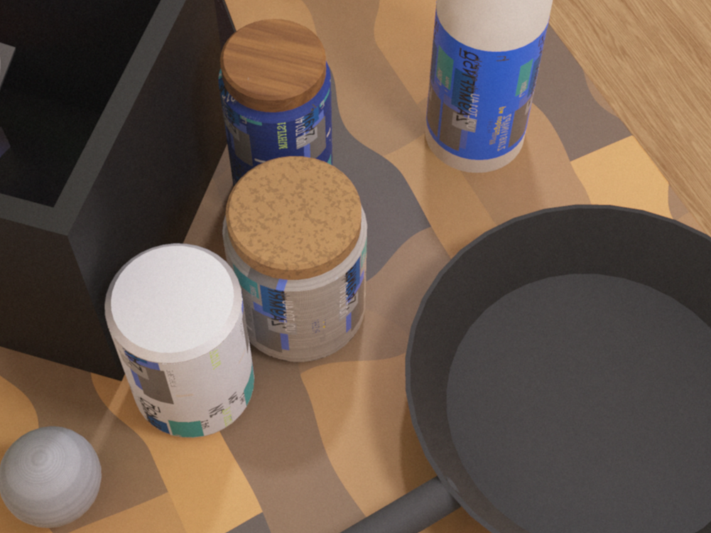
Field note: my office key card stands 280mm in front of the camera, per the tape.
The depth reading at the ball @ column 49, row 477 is 666mm.
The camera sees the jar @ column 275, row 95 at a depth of 698mm.
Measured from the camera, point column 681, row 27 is 2089mm away.
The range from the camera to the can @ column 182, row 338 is 647mm.
